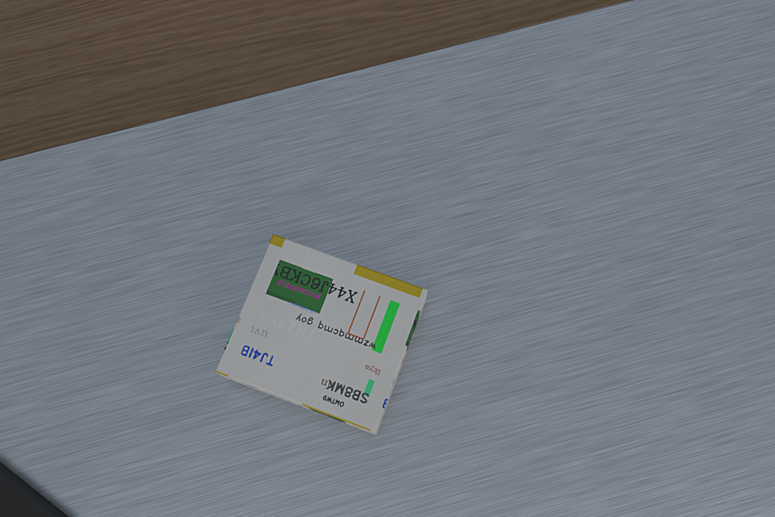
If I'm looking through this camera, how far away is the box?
41.5 cm
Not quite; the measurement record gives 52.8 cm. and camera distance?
52.8 cm
